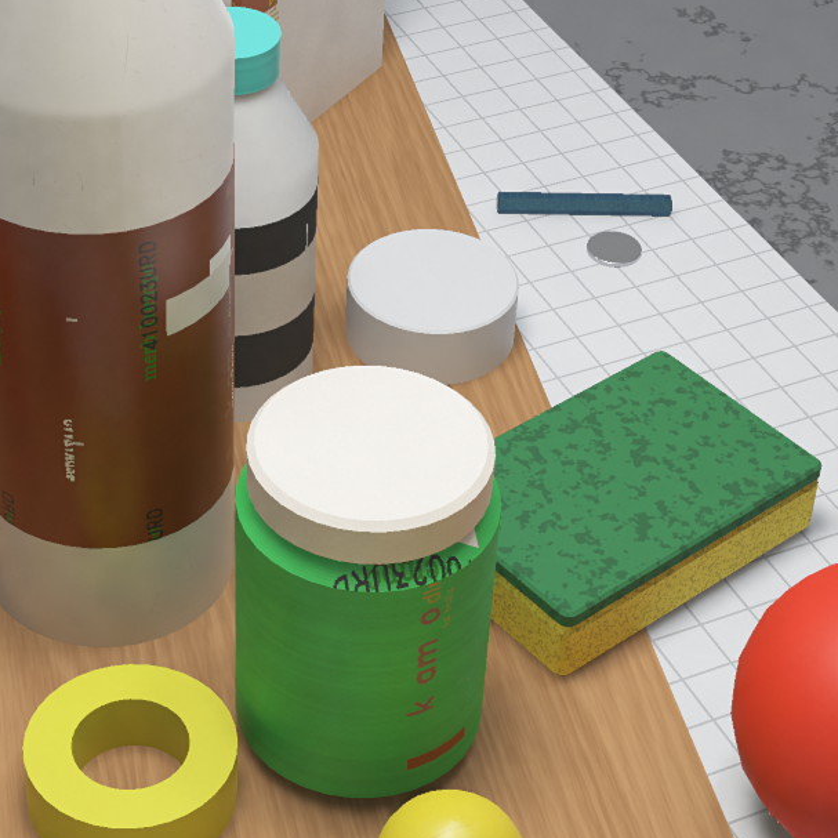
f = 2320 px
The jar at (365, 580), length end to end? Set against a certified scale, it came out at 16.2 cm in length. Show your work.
Physical span = 16.2 cm (given)
So the length is 16.2 cm.
